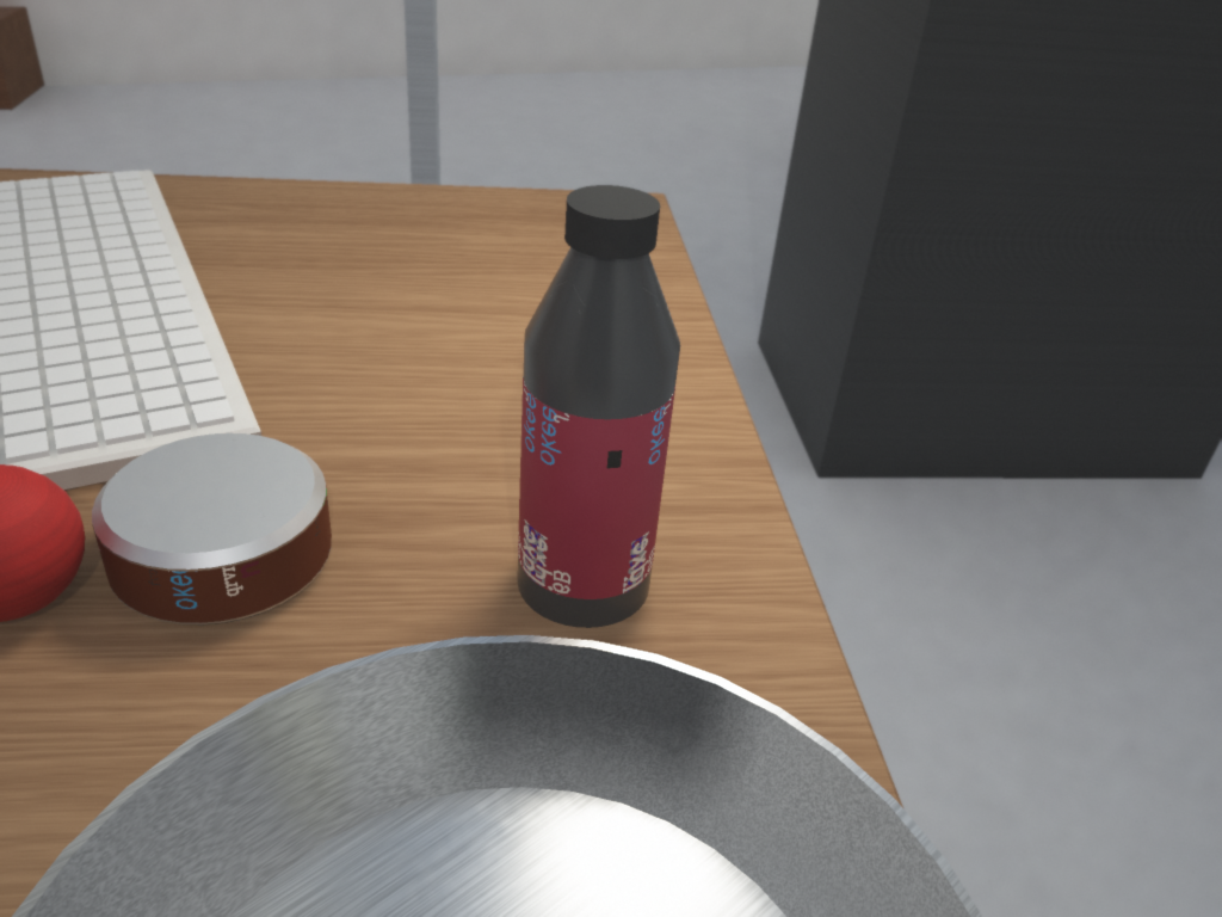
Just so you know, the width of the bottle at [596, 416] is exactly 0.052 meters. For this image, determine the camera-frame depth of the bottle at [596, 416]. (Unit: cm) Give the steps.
Real size ≈ 5.2 cm (as stated)
Edges: (523, 403), (672, 409)
Apparent size = √((672 − 523)² + (409 − 403)²) = 149 px
Focal length ≈ 1010 px
Depth = focal length × real size ÷ apparent size = 1010 × 5.2 ÷ 149 = 35.2 cm
